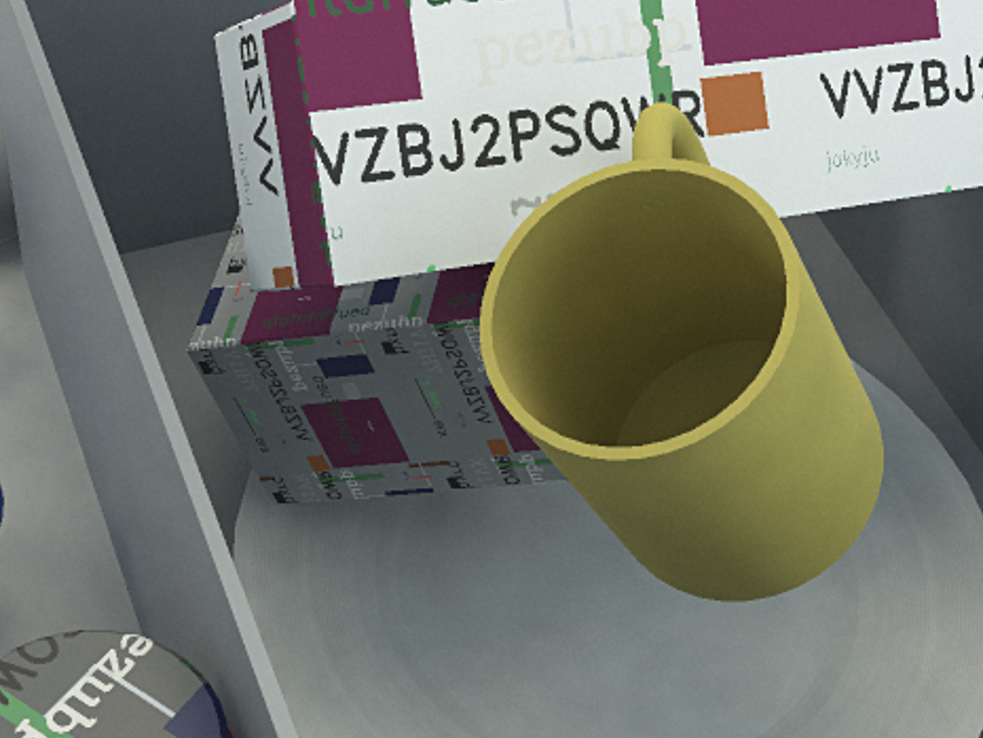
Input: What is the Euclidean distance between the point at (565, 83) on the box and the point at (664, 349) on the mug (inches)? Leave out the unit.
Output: 3.1
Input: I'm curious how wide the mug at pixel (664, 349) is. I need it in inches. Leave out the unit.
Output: 2.9
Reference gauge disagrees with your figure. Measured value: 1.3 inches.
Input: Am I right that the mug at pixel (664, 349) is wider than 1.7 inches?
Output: No.
